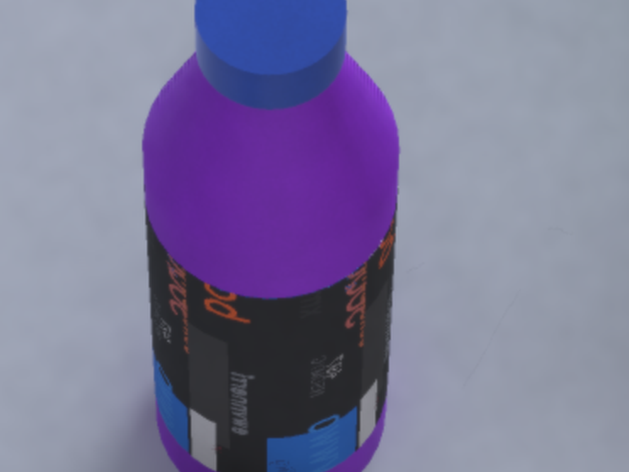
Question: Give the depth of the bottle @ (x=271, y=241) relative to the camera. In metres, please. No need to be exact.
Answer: roughly 0.84 metres

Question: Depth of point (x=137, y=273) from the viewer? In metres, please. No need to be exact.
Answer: roughly 0.98 metres

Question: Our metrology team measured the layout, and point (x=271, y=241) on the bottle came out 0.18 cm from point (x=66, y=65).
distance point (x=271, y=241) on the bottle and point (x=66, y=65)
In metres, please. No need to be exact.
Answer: 0.18 cm can't be right. It looks like about 0.18 metres.

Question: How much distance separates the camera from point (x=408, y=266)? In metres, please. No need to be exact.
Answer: roughly 0.98 metres

